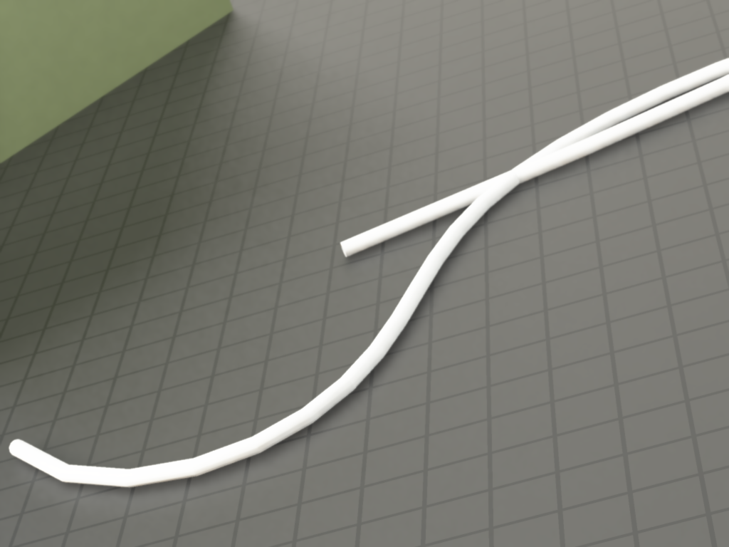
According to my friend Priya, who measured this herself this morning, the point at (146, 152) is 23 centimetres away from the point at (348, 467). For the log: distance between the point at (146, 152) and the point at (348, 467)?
23 centimetres
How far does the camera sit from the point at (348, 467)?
41.7 centimetres
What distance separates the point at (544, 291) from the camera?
45.6 centimetres
